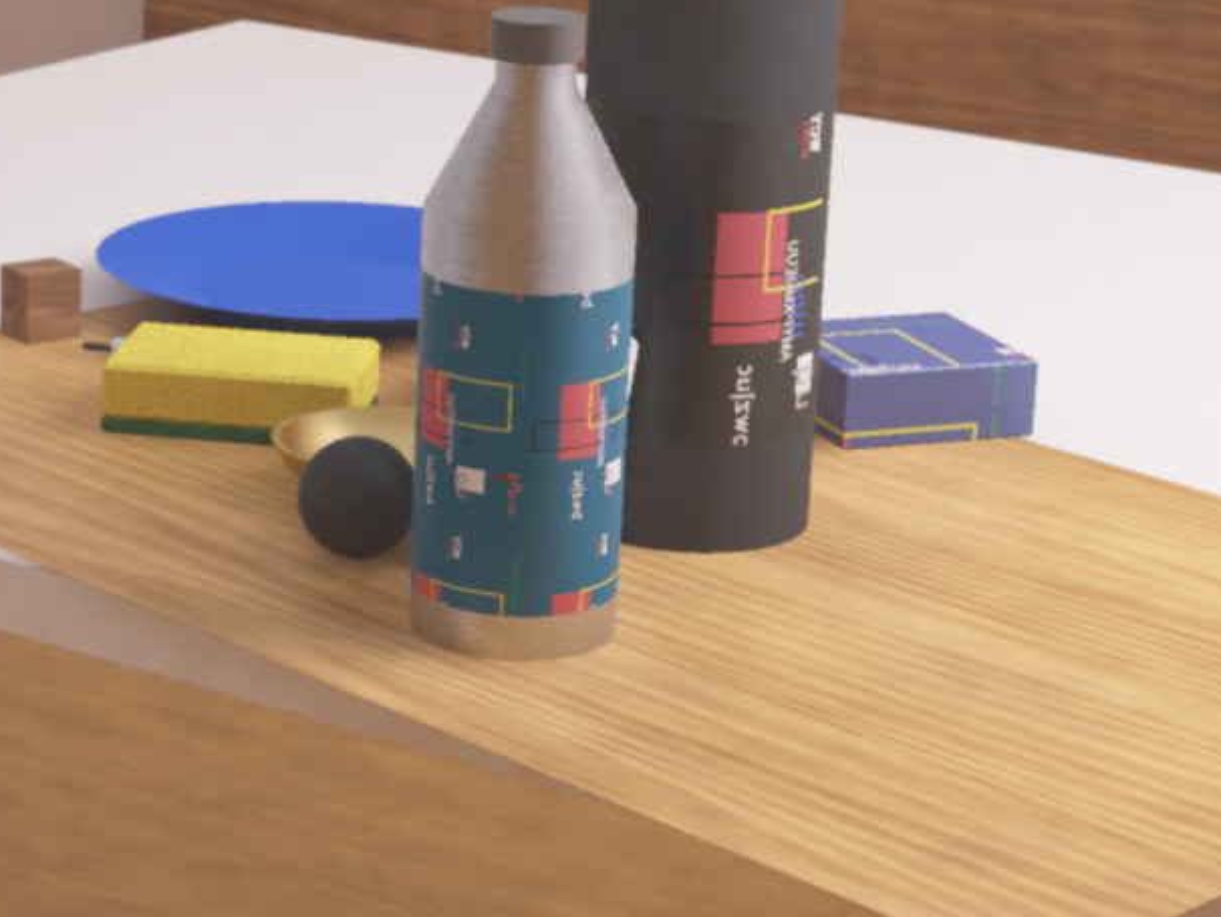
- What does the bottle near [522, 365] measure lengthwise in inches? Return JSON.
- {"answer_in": 8.2}
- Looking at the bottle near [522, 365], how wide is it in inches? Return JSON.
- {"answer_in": 2.6}
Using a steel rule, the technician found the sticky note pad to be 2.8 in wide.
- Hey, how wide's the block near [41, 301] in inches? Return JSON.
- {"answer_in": 1.3}
